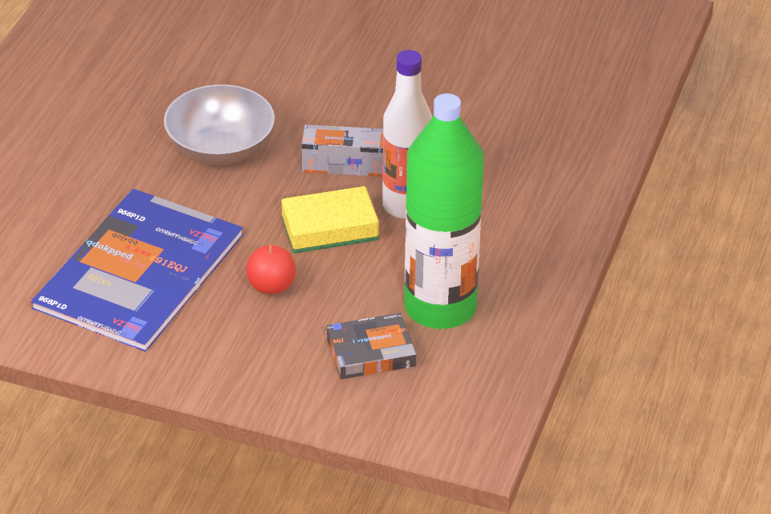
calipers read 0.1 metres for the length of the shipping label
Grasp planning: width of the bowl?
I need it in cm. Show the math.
Depth ≈ 308.2 cm
Edge pixels: (165, 124), (273, 124)
Size in the image = 273 − 165 = 108 px
Focal length ≈ 2390 px
Physical size = depth × size in the image ÷ focal length = 308.2 × 108 ÷ 2390 = 13.9 cm
